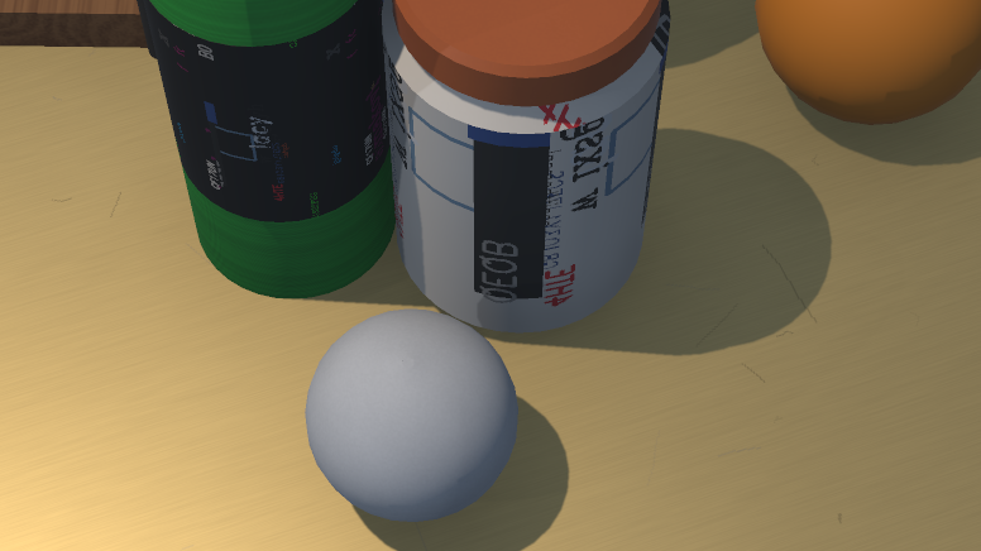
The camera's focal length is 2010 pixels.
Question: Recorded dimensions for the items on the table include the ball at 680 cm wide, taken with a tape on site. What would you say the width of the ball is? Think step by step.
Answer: 680 cm can't be right, so I'll go by the picture.
Distance from the camera ~ 52.2 cm
Edges: (316, 463), (506, 368)
Size in pixels = sqrt((506 - 316)**2 + (463 - 368)**2) = 212 px
True size = distance from the camera * size in pixels / focal length = 52.2 * 212 / 2010 = 5.5 cm
